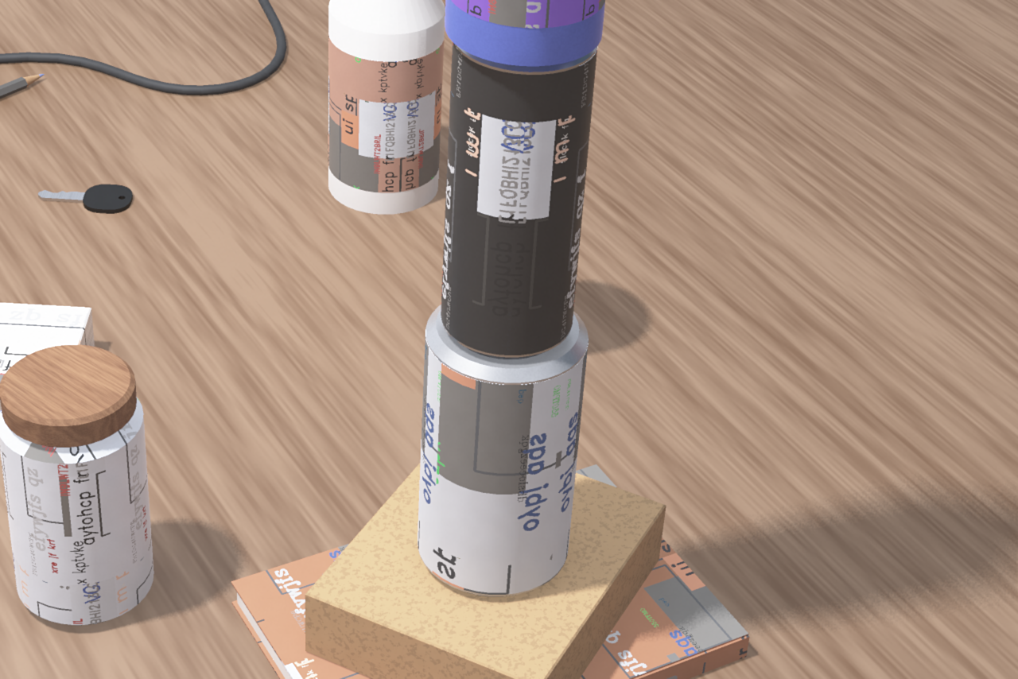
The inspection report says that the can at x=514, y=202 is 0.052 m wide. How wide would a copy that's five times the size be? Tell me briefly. That would be 0.26 m.
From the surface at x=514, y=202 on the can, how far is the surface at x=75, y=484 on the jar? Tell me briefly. 0.238 m
